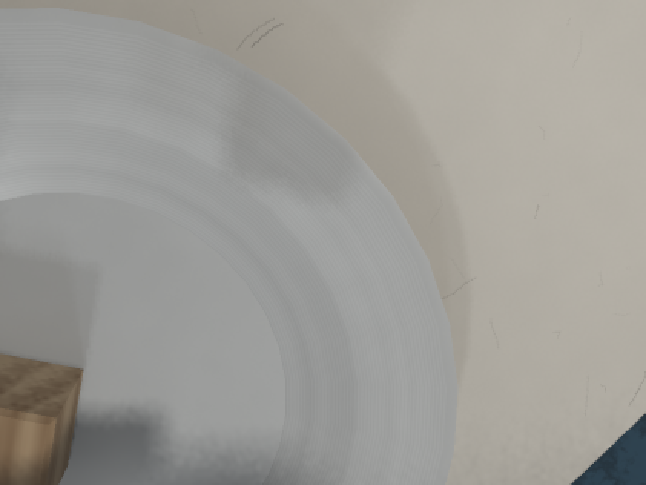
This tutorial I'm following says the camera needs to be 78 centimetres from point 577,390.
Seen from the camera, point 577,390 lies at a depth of 22 centimetres.
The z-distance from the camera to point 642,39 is 19.6 centimetres.
